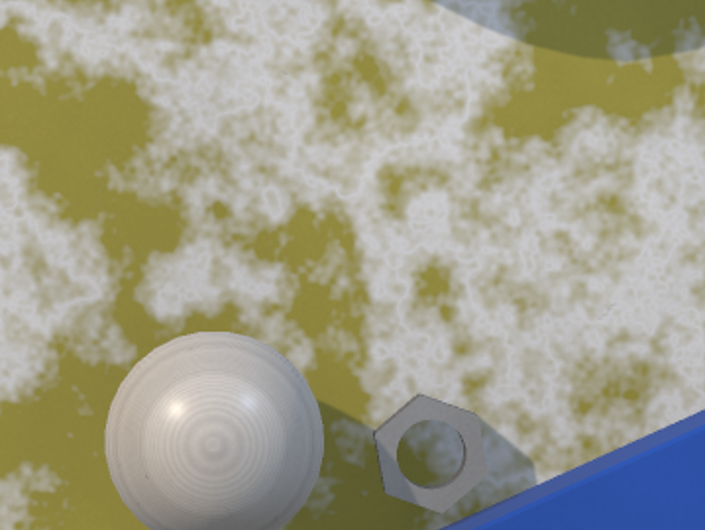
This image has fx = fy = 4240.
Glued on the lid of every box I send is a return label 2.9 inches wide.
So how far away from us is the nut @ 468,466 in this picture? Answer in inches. 30.7 inches or so.
